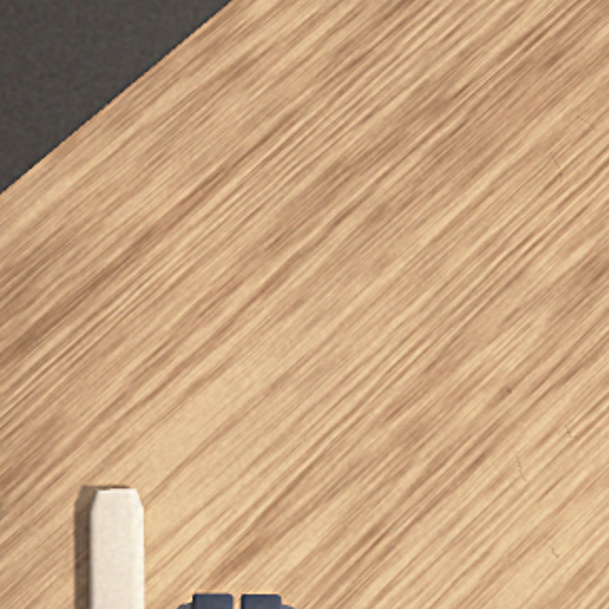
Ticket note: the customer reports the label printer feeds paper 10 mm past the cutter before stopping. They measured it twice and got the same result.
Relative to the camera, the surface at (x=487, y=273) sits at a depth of 216 mm.
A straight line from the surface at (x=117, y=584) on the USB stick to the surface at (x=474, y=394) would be 116 mm long.
